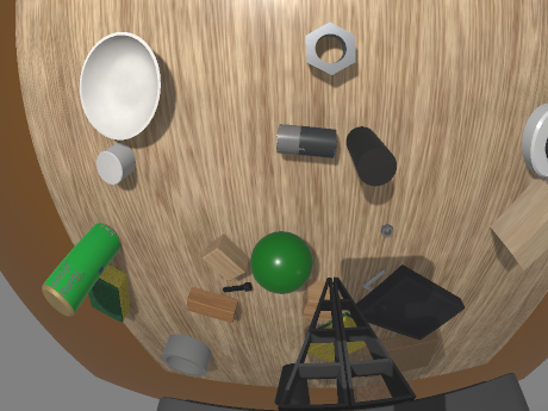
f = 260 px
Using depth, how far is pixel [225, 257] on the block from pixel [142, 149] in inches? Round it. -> Roughly 6 inches.
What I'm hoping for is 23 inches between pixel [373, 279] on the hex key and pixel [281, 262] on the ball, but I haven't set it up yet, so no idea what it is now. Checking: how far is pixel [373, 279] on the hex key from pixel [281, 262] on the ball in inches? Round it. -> Roughly 6 inches.
